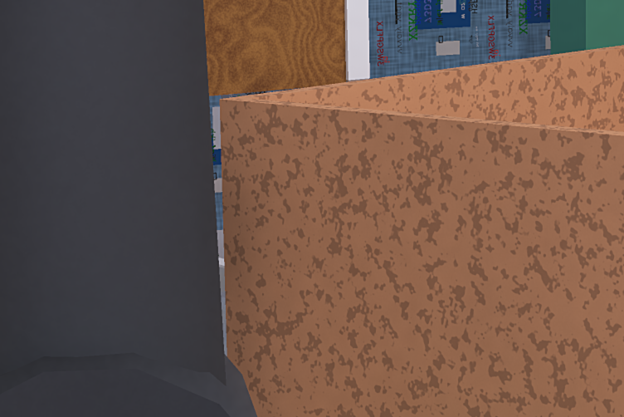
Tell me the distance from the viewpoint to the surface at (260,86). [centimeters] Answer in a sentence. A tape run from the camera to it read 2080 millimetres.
It's 208 centimetres away.
